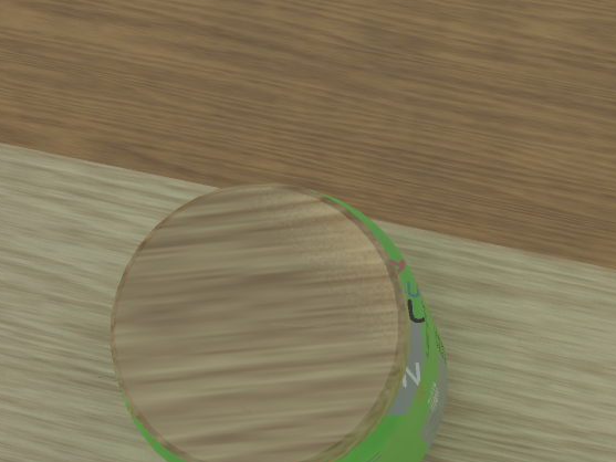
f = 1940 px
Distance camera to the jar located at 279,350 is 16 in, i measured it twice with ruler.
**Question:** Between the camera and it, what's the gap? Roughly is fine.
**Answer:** 16 in.

